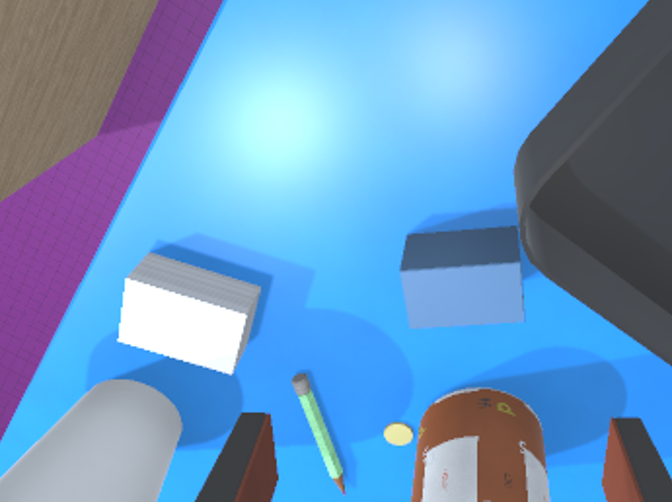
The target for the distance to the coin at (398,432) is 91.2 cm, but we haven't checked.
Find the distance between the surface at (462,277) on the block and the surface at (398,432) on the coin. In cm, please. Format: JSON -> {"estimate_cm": 14.6}
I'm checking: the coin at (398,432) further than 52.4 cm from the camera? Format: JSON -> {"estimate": false}
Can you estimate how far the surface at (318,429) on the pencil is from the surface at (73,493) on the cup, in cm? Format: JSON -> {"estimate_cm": 13.1}
